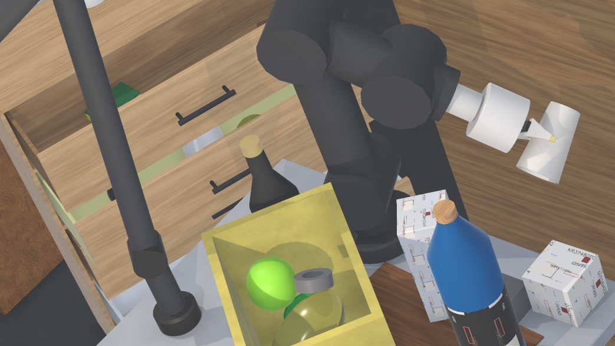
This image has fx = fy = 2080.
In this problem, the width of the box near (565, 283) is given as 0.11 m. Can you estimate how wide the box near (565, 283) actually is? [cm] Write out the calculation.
Actual size ~ 11.0 cm (as stated)
Answer: 11.0 cm
